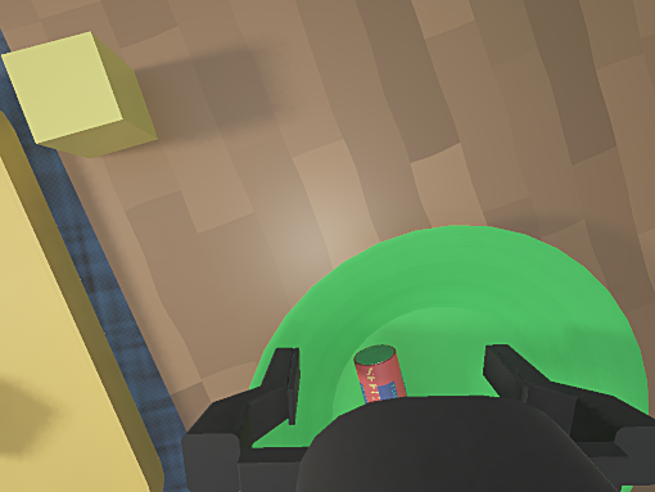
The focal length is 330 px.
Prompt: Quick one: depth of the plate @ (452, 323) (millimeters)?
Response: 175 mm

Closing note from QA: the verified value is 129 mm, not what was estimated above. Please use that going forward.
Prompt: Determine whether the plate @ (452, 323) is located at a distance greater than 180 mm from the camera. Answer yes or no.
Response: no

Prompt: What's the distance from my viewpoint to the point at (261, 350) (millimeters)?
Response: 126 mm

